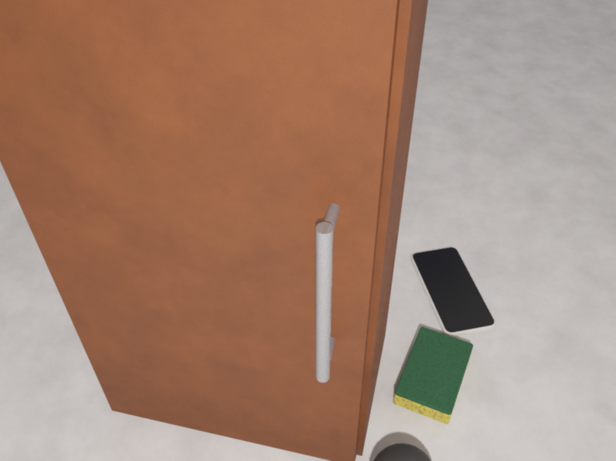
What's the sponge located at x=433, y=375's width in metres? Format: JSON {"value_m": 0.065}
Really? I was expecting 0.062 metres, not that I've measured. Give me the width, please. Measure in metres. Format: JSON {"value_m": 0.065}
